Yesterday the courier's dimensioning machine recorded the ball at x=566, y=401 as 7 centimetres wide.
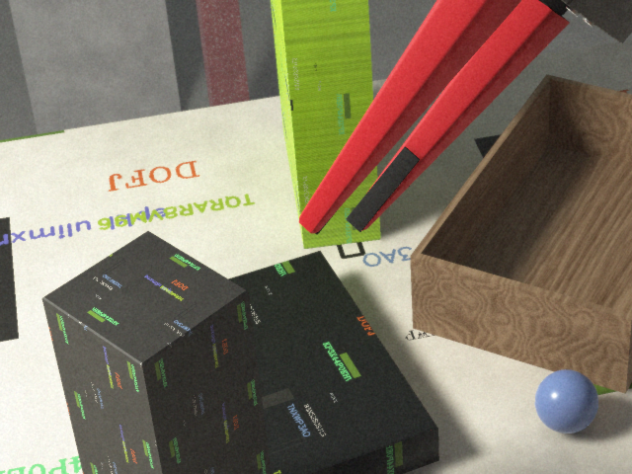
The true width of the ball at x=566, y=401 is 7 centimetres.
